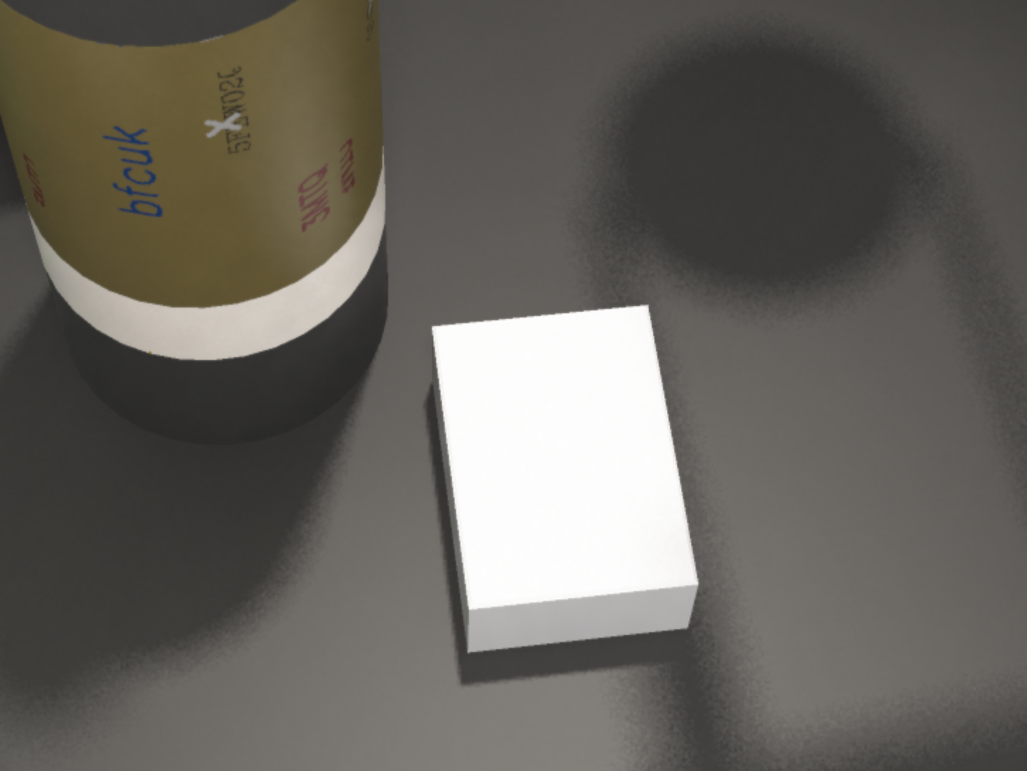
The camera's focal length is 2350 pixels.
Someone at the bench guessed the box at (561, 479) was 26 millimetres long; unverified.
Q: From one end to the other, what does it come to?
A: around 71 millimetres
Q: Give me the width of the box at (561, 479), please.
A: around 49 millimetres
